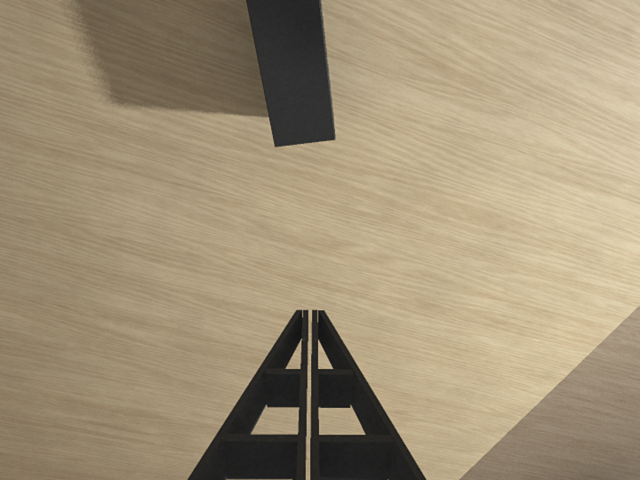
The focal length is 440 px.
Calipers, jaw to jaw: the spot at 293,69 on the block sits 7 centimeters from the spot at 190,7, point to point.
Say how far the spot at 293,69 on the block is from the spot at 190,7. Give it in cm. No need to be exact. 7 centimeters
